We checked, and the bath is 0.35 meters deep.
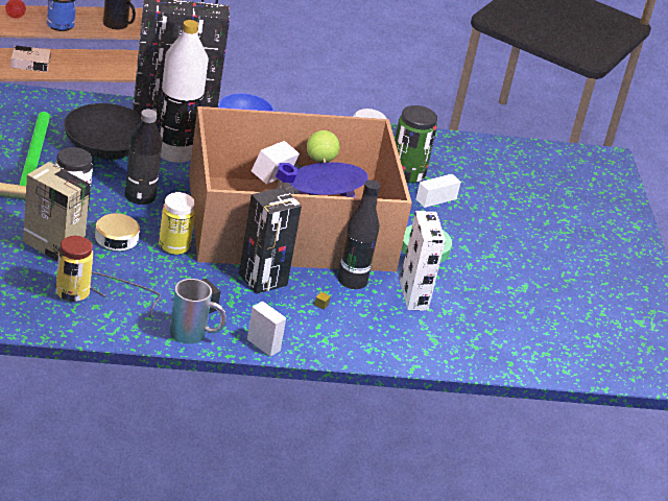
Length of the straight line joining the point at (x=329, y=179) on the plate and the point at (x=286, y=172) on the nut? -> about 0.1 meters
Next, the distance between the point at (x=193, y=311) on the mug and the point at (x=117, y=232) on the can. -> about 0.32 meters
